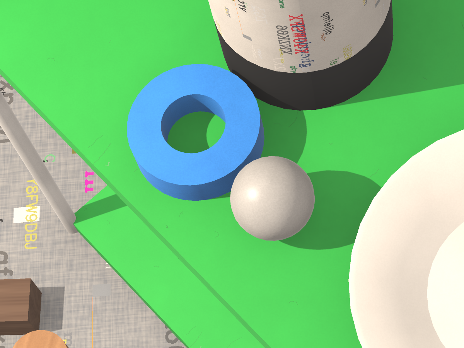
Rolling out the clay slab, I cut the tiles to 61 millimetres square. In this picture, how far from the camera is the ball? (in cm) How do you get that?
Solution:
Actual size: about 3.9 cm
Endpoints: (242, 228), (302, 168)
Size in pixels = sqrt((302 - 242)^2 + (228 - 168)^2) = 85 px
Focal length: about 1410 px
Distance = focal length * actual size / size in pixels = 1410 * 3.9 / 85 = 64.7 cm
